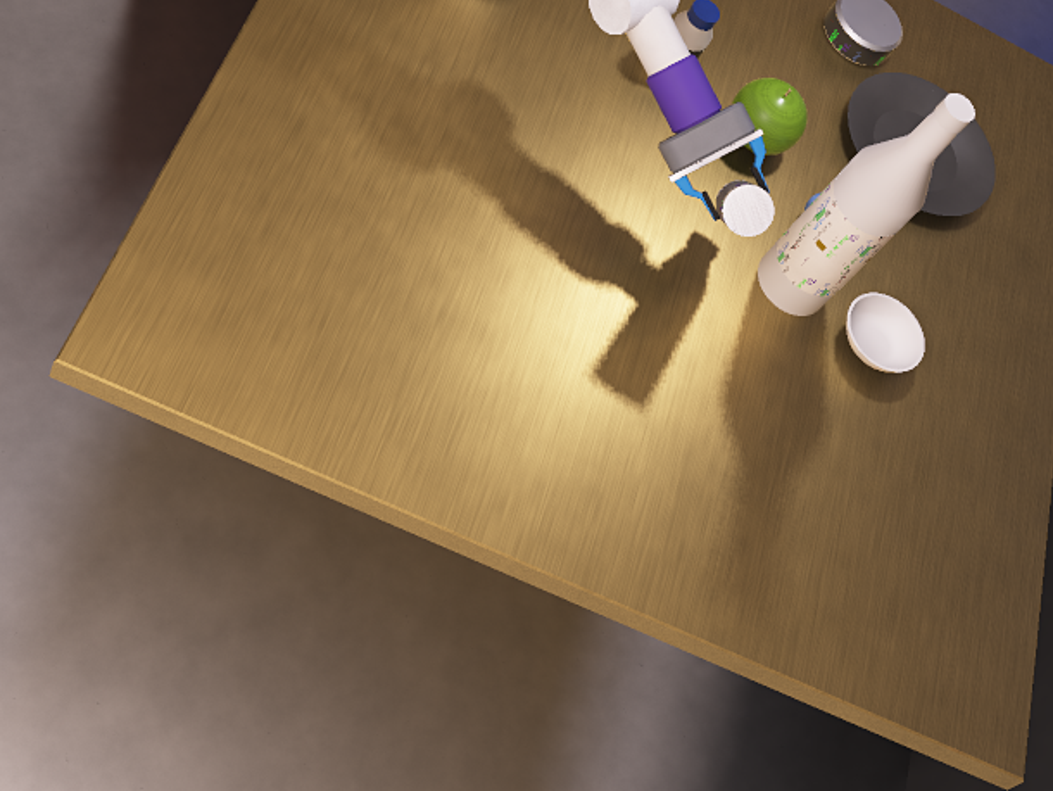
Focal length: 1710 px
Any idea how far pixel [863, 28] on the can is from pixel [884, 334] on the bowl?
0.37 meters.
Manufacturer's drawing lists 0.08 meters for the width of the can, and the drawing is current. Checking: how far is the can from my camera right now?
1.79 meters.
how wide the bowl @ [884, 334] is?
0.07 meters.
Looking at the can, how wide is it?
0.08 meters.
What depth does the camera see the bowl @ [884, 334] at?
1.63 meters.
